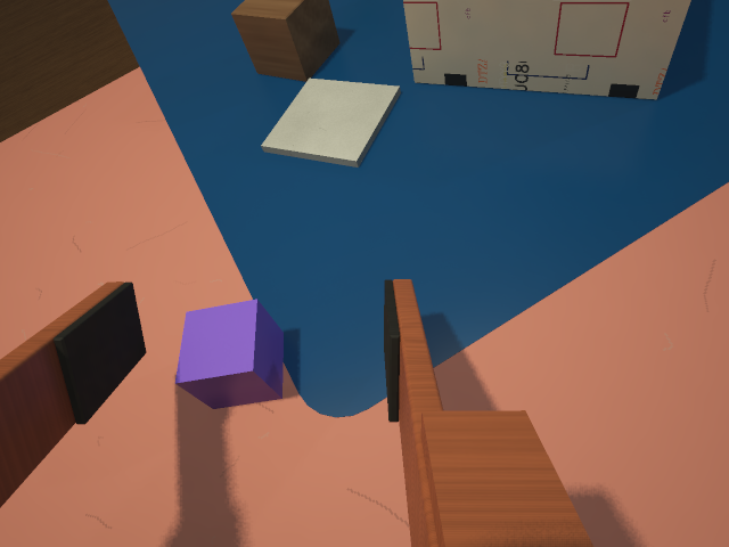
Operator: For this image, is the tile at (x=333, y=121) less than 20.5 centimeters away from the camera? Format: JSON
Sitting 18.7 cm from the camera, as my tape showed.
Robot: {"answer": true}
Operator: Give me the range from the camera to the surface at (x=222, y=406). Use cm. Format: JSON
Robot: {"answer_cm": 13.2}
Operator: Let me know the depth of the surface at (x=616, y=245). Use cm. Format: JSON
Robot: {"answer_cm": 13.5}
